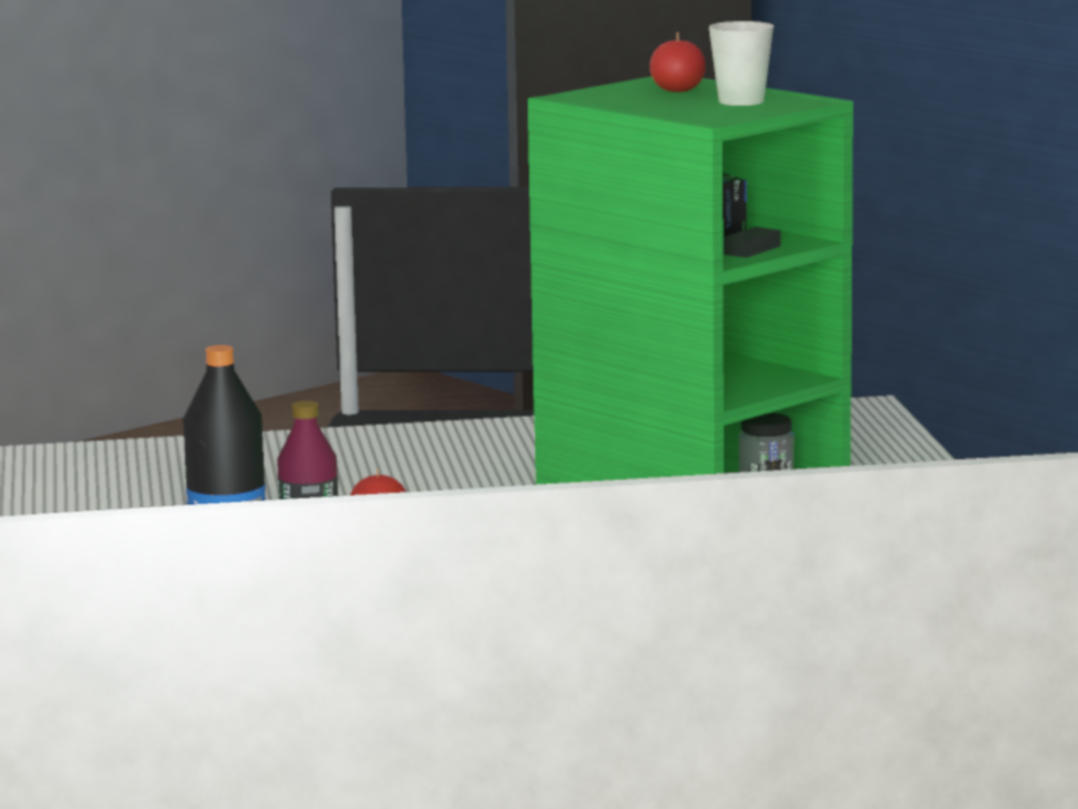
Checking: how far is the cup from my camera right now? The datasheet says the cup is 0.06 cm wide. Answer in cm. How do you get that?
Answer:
0.06 cm can't be right, so I'll go by the picture.
Physical span ~ 6.1 cm
Opposite edges: (714, 63), (767, 63)
Span in pixels = 767 - 714 = 53 px
Focal length ~ 3280 px
Distance = focal length * physical span / span in pixels = 3280 * 6.1 / 53 = 377.5 cm
